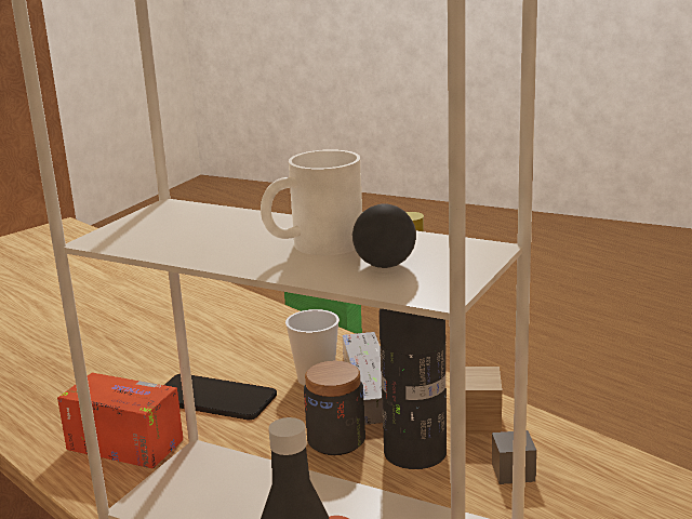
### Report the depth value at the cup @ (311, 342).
Around 128cm

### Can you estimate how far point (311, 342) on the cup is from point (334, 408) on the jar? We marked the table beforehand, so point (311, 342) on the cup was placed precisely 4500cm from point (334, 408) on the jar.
I think there's been a mix-up: it looks like 17.2cm, not 4500cm.

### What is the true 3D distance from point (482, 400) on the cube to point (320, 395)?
Around 20.2cm

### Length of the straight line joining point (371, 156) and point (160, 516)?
Around 388.9cm

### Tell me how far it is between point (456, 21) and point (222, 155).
Around 468.9cm

